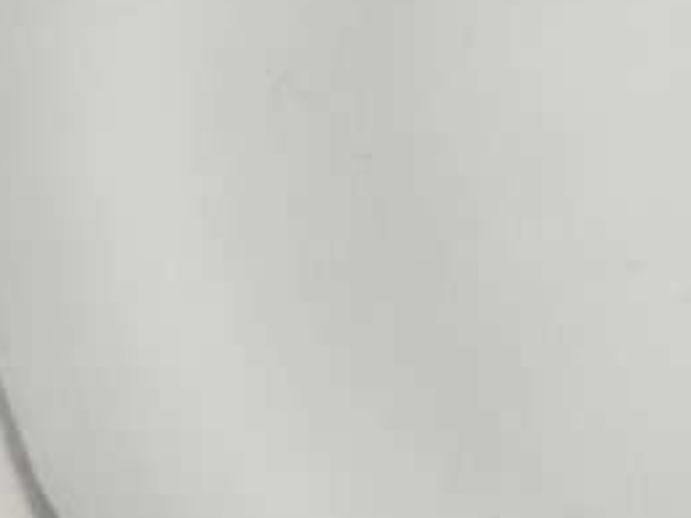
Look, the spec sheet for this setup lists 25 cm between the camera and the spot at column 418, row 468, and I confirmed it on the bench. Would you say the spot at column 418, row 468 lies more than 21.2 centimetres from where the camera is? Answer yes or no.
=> yes
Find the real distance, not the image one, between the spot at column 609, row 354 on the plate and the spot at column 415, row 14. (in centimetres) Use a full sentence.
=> The Euclidean distance from the spot at column 609, row 354 on the plate to the spot at column 415, row 14 measures 8.1 centimetres.
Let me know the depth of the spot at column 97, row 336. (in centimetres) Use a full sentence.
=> The range from the camera to the spot at column 97, row 336 is 24.9 centimetres.
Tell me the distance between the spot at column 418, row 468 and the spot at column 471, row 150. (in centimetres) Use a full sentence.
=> Measured point to point, the spot at column 418, row 468 and the spot at column 471, row 150 are 6.6 centimetres apart.
